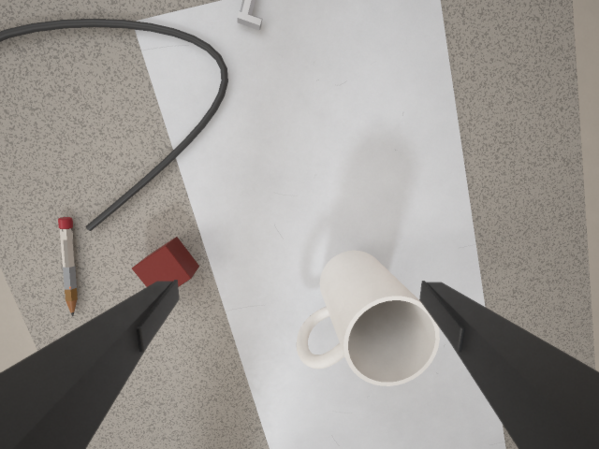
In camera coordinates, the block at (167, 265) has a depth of 11 inches.
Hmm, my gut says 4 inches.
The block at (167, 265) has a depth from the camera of 11 inches.
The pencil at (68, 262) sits 12 inches from the camera.
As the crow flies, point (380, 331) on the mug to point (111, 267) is 10 inches.
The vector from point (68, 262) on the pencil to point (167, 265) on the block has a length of 4 inches.
